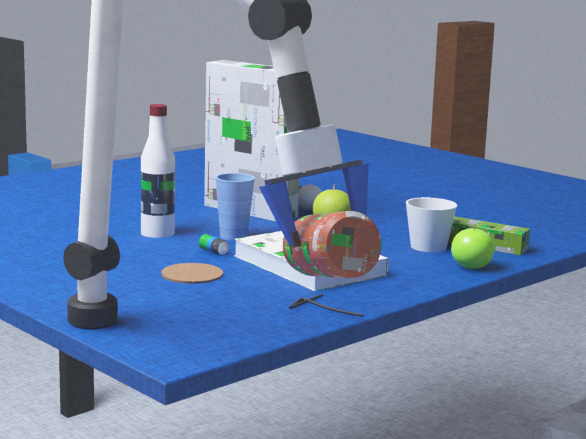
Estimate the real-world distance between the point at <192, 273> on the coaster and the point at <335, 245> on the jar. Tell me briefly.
About 0.58 m, straight-line.
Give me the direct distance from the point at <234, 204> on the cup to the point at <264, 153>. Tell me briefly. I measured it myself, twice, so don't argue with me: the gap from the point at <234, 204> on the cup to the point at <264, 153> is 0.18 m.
It comes to 0.18 m.
